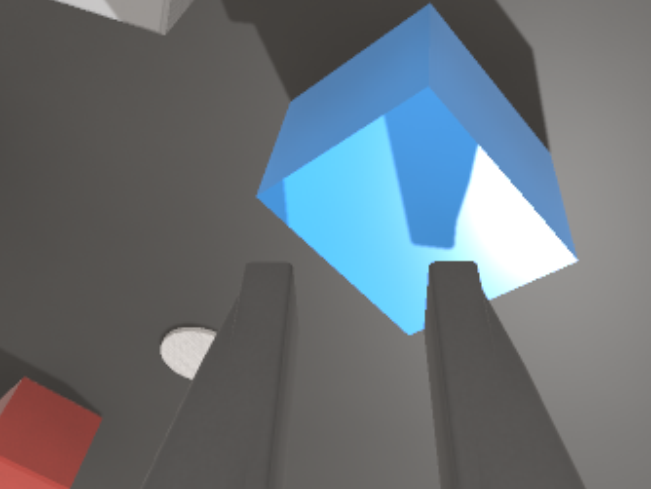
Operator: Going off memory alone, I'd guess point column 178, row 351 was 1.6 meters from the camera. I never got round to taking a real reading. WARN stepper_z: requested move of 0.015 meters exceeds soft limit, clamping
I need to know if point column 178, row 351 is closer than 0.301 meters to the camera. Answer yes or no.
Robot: yes
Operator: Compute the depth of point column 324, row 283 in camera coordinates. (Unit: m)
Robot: 0.185 meters
